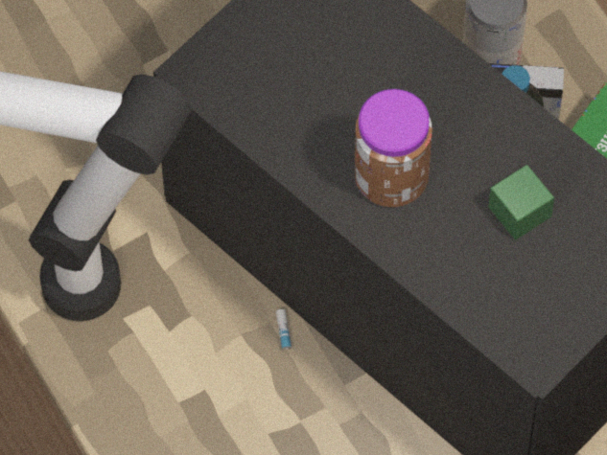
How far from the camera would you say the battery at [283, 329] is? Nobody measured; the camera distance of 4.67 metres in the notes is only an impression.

3.6 metres

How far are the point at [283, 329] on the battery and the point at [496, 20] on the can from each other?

0.4 metres

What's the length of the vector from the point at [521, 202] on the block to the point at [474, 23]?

0.39 metres

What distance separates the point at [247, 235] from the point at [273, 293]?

0.1 metres

